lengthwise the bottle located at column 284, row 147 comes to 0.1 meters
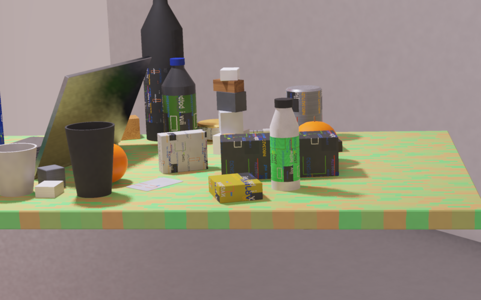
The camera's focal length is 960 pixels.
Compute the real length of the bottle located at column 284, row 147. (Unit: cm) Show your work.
Real size ≈ 10.0 cm (as stated)
So the length is 10.0 cm.
